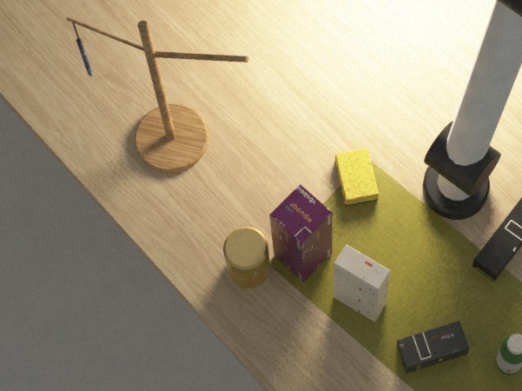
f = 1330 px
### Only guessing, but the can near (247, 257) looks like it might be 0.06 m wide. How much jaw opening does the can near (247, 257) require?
0.07 m.

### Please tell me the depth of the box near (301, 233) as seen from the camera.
2.11 m.

